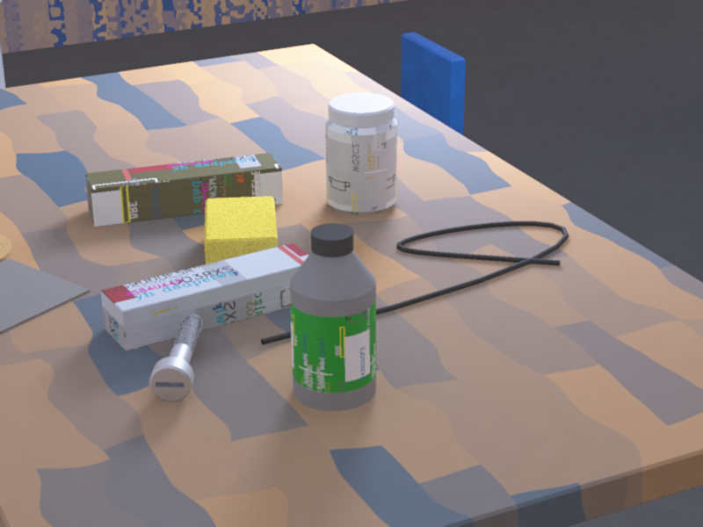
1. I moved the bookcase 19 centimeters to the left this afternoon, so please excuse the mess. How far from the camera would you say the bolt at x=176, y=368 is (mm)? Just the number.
1037
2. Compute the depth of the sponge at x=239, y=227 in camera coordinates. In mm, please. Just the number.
1245
